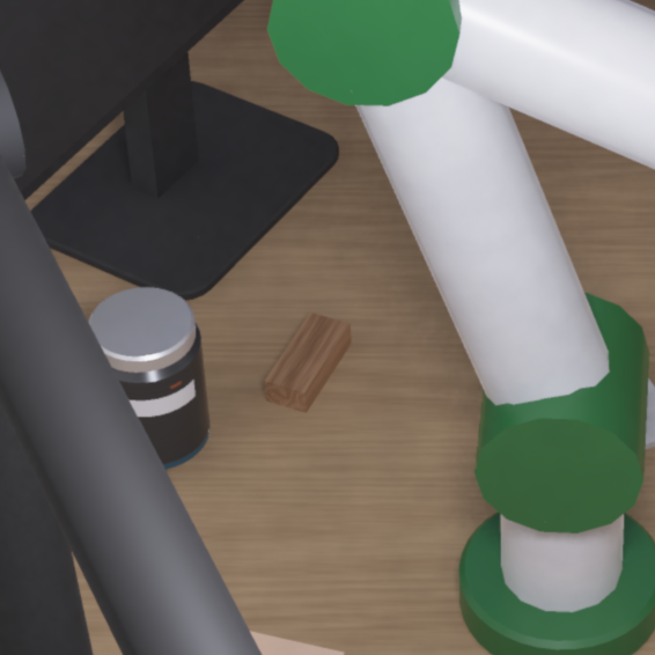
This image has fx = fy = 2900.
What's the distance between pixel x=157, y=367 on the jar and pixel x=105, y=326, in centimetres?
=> 5 centimetres
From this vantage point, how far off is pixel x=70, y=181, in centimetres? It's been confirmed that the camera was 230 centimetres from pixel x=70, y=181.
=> 230 centimetres
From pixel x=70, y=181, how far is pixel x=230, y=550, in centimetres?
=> 41 centimetres
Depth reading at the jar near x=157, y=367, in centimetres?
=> 201 centimetres
